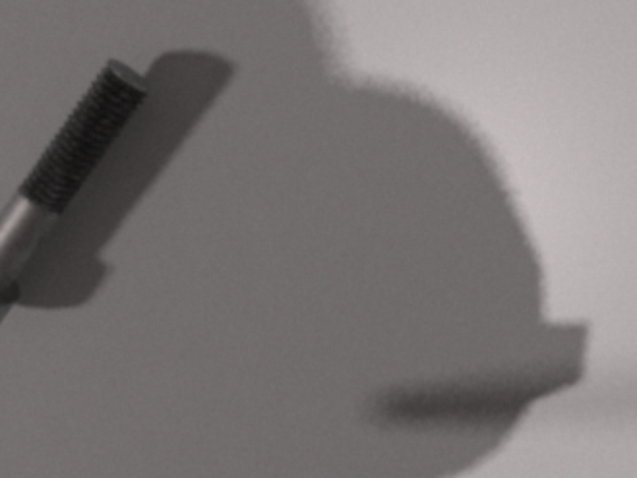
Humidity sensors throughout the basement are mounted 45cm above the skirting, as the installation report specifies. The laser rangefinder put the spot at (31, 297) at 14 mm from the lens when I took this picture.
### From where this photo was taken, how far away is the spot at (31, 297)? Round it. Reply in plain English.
That 14 mm doesn't fit this picture. I'd estimate 14cm.

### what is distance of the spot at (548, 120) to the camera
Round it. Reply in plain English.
Estimated at 12cm.

